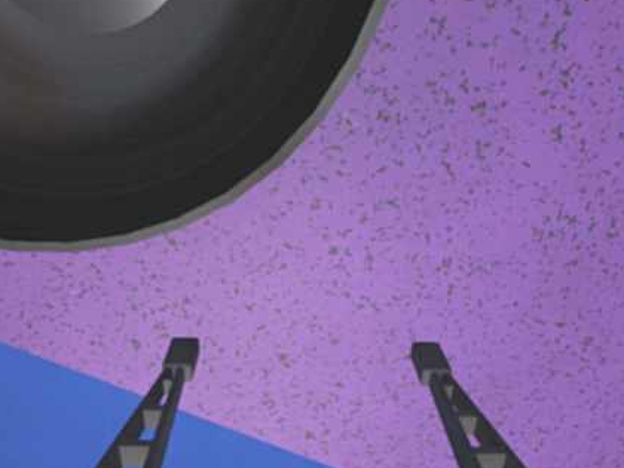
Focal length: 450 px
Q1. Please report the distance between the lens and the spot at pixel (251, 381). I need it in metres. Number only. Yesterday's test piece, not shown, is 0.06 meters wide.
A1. 0.221

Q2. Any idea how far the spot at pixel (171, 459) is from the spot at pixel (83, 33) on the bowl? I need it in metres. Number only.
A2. 1.576

